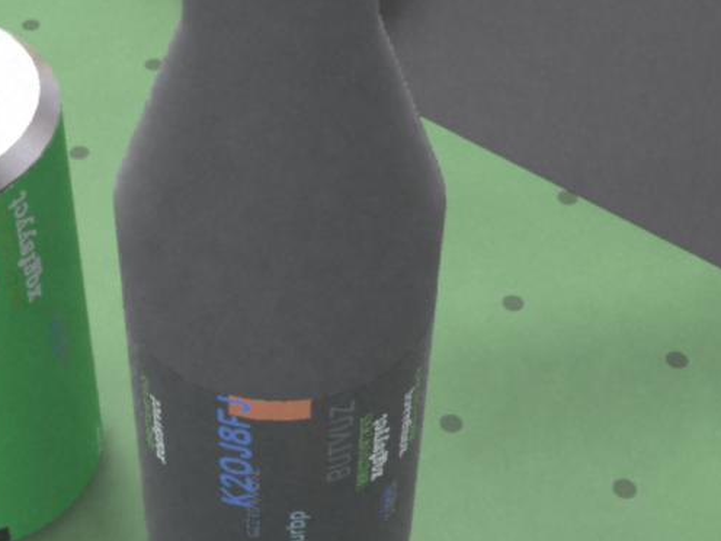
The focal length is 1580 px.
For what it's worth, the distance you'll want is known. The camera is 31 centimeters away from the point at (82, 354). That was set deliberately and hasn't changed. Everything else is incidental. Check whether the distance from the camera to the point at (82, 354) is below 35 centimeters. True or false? true
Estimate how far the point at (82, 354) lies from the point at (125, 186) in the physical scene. 9 centimeters
